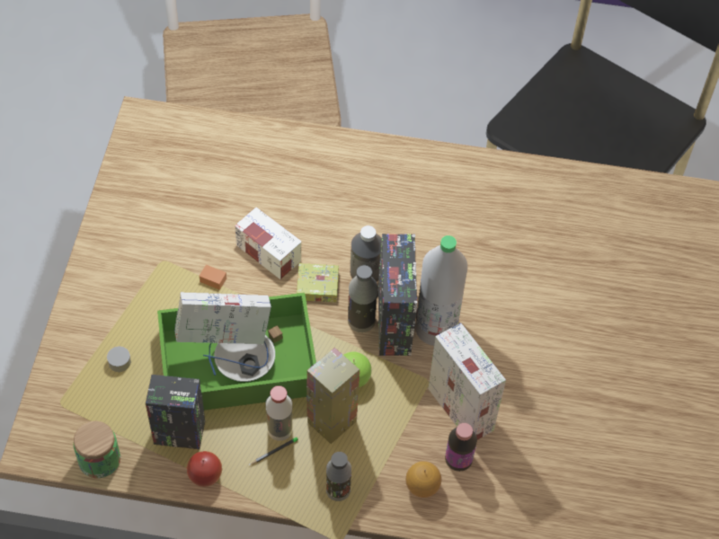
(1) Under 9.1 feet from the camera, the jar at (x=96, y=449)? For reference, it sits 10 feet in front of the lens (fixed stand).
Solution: No.
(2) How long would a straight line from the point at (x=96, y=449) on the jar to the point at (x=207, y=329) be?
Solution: 1.2 feet.
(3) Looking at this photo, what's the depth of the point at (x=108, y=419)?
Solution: 10.5 feet.
